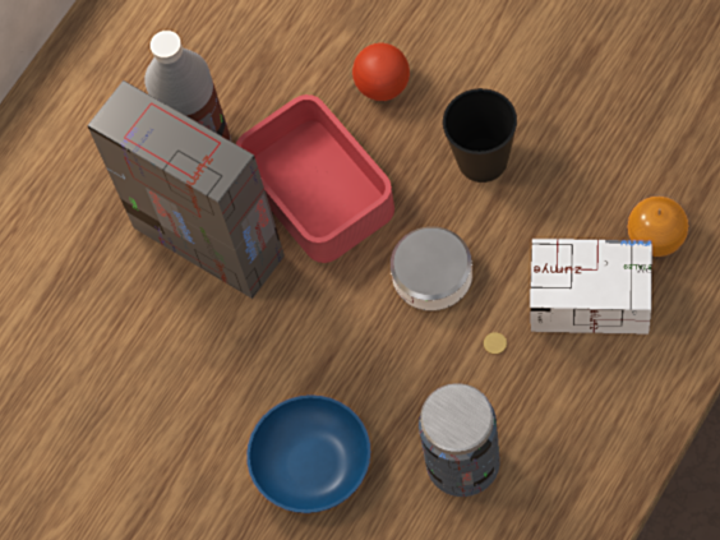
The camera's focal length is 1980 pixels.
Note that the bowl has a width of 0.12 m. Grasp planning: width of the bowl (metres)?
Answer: 0.12 m
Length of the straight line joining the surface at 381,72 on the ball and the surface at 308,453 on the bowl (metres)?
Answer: 0.42 m
